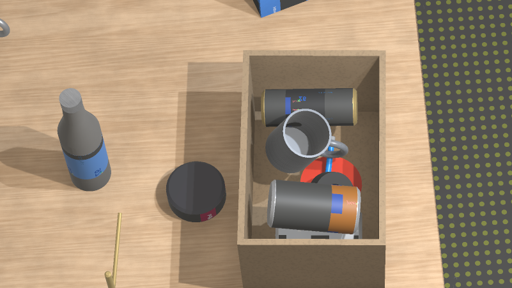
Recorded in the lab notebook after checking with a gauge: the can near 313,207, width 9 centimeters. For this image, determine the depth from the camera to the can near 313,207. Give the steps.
True size ≈ 9.0 cm (given)
Opposite edges: (311, 231), (316, 183)
Size in the image = √((316 − 311)² + (231 − 183)²) = 48 px
Focal length ≈ 2070 px
Distance from the camera = focal length × true size / size in the image = 2070 × 9.0 / 48 = 388.1 cm
